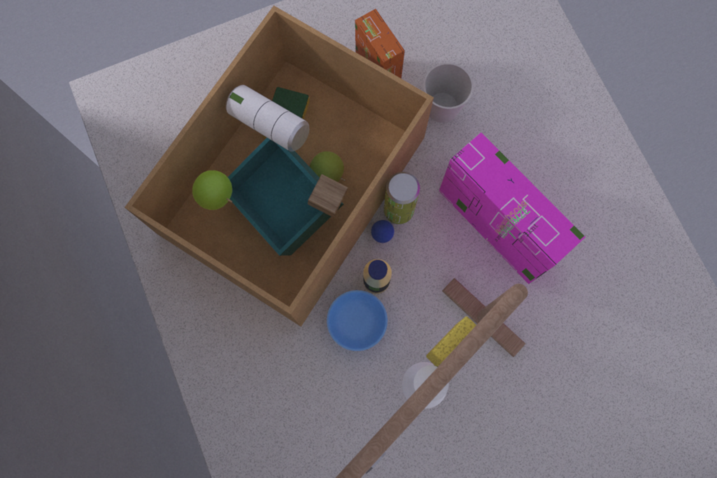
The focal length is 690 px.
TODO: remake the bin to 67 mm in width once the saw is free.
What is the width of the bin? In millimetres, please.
165 mm wide.

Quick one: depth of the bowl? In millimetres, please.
The bowl sits about 1158 mm away.

